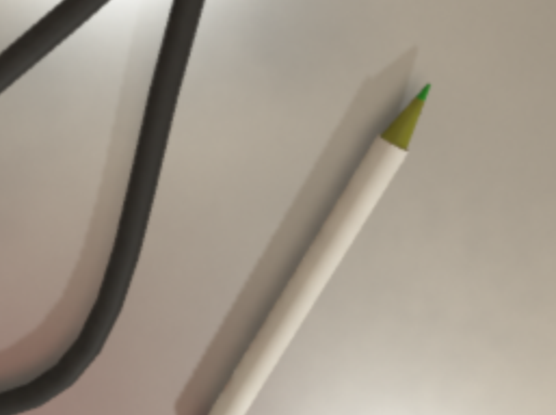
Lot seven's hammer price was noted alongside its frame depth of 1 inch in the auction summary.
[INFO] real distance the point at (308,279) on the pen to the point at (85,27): 3 inches
